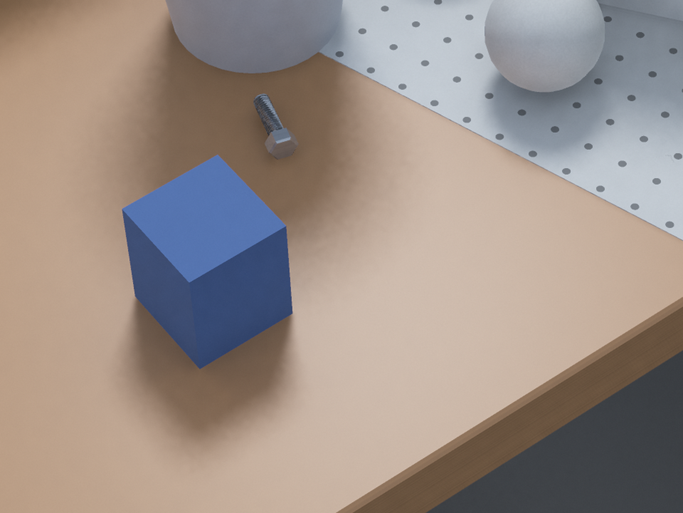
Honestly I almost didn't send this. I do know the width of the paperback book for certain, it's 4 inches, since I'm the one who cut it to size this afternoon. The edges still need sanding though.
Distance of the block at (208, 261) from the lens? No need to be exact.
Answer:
around 31 inches
